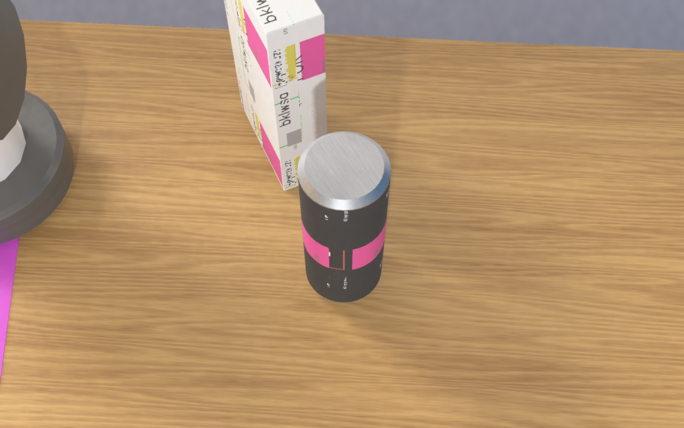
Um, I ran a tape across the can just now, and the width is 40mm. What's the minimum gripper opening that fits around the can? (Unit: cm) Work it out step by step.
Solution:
Real size: about 4.0 cm (as stated)
There's nothing to calculate: the width is 4.0 cm.
